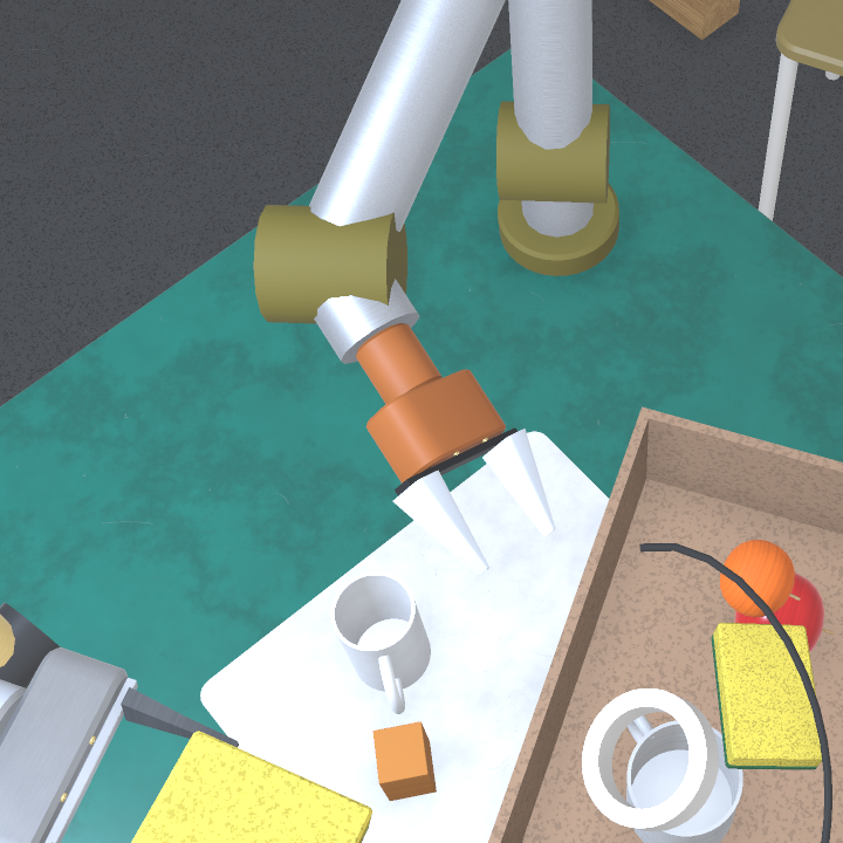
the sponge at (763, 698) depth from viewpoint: 42.3 inches.
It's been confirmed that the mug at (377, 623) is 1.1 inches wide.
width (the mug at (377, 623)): 1.1 inches.
